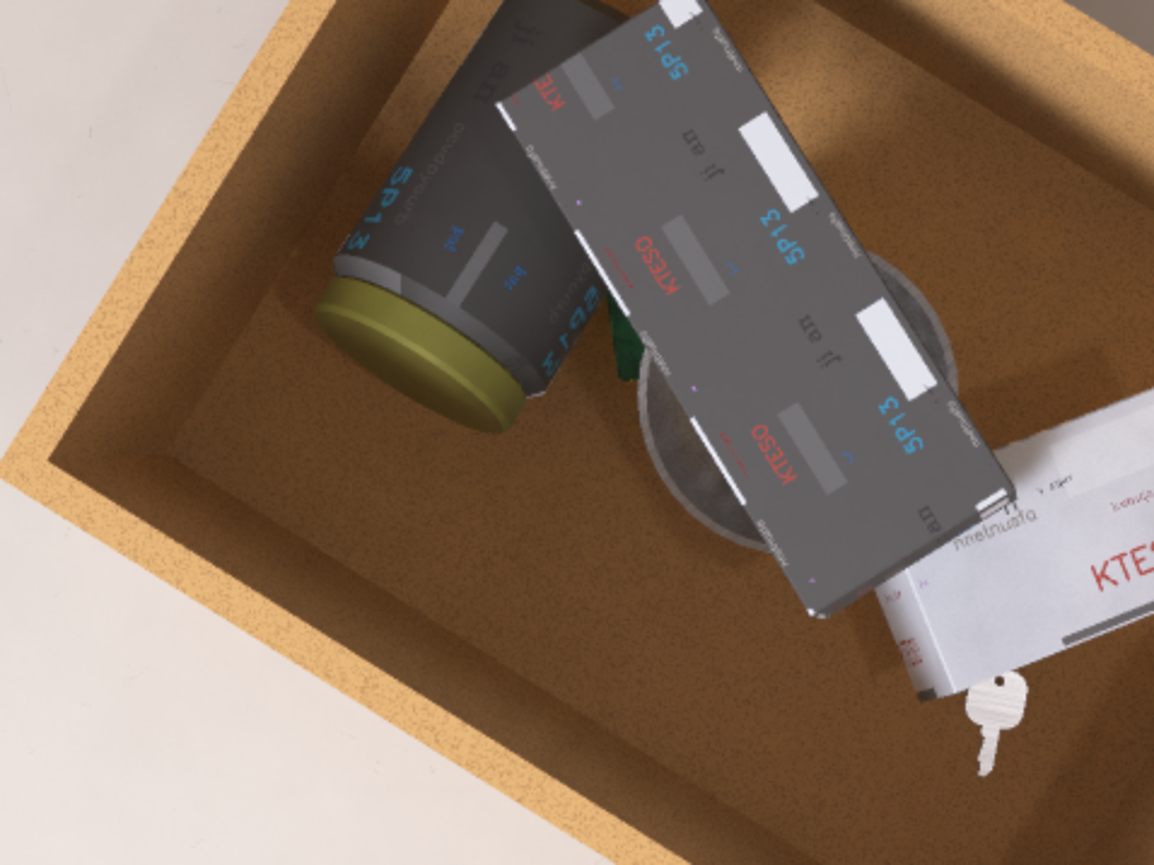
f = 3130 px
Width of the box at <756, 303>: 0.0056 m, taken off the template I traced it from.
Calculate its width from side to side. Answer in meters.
It looks closer to 0.073 m, so I'd double-check that 0.0056 m.

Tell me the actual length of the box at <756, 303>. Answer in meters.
0.194 m

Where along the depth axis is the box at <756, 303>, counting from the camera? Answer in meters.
0.987 m

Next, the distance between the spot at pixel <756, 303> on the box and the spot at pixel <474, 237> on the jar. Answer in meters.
0.128 m

